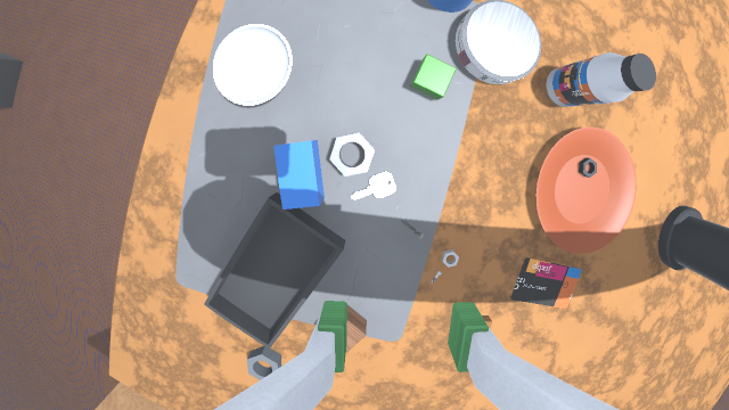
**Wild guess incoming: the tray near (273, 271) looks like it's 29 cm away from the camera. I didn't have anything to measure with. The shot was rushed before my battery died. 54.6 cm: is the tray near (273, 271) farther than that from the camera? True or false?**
false

